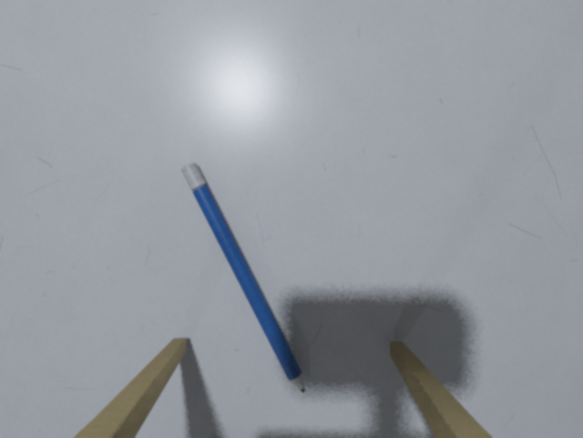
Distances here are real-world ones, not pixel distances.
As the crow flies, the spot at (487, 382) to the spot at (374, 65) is 6 inches.
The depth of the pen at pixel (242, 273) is 6 inches.
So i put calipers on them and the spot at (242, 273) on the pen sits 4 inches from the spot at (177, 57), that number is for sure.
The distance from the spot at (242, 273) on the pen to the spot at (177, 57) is 4 inches.
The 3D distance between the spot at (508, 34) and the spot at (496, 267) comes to 4 inches.
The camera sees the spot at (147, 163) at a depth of 7 inches.
